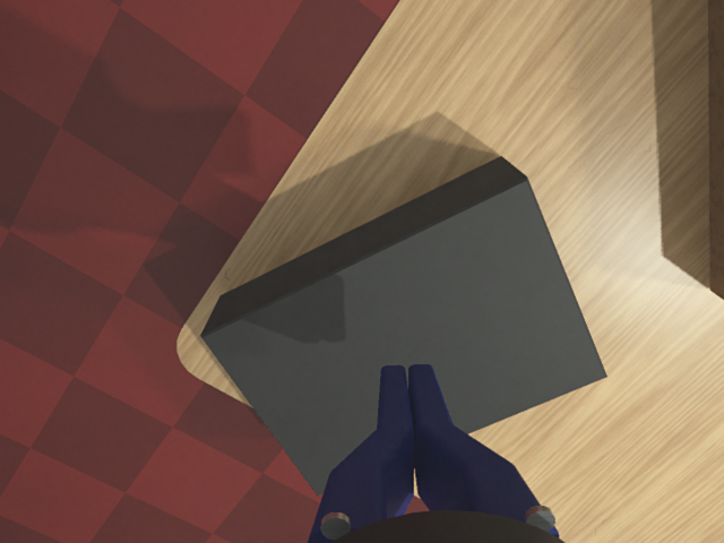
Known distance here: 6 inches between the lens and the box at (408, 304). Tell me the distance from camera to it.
That's given as 6 inches.
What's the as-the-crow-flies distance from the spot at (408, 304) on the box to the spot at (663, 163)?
Straight line: 3.5 inches.
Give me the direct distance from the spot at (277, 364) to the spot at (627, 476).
Straight line: 5.9 inches.
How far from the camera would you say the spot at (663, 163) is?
It's 6.5 inches away.
